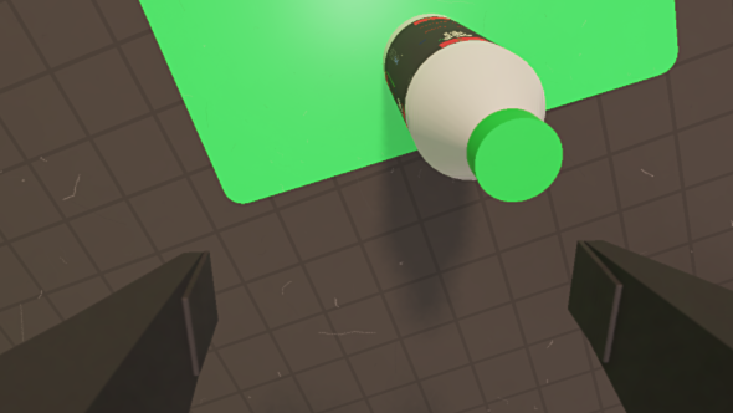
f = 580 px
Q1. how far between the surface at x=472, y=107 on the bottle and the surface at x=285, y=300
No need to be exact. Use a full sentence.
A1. In the real scene, the surface at x=472, y=107 on the bottle and the surface at x=285, y=300 are separated by 26 cm, point to point.

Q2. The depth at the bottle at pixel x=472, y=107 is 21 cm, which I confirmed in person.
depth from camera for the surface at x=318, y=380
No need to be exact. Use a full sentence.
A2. In camera coordinates, the surface at x=318, y=380 has a depth of 45 cm.

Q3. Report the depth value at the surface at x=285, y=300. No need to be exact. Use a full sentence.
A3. The distance from the camera to the surface at x=285, y=300 is 42 cm.

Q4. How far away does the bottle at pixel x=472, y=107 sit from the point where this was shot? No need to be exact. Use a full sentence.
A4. The z-distance from the camera to the bottle at pixel x=472, y=107 is 21 cm.

